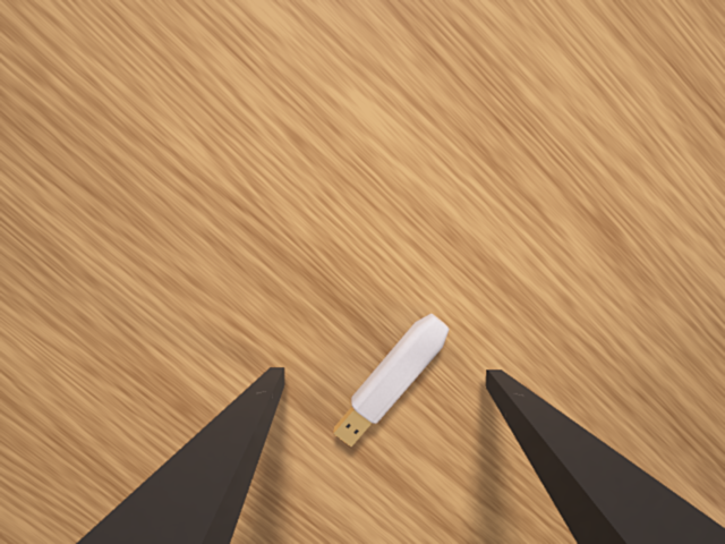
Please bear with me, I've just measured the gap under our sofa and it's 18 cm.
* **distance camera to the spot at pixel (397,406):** 16.7 cm
